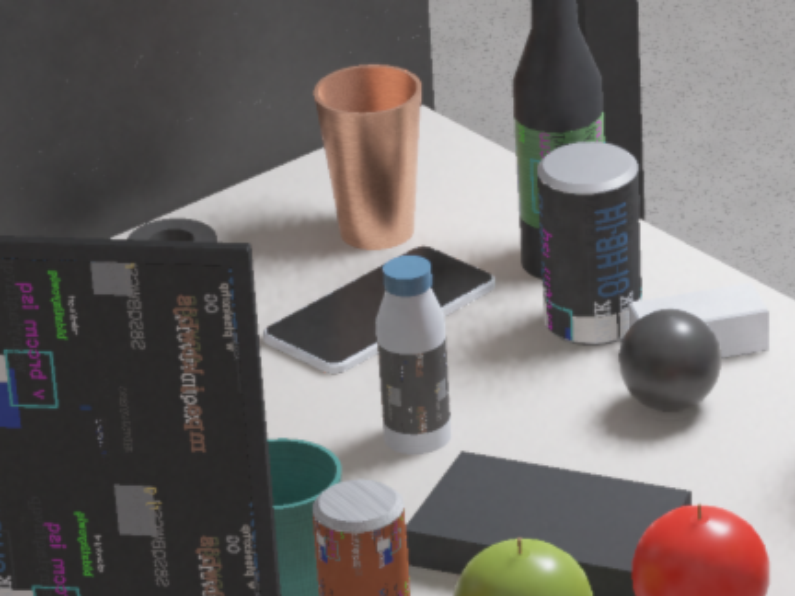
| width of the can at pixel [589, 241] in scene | 0.06m |
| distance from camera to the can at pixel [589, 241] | 2.98m |
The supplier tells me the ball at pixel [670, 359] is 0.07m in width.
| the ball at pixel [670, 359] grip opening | 0.07m |
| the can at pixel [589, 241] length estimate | 0.14m |
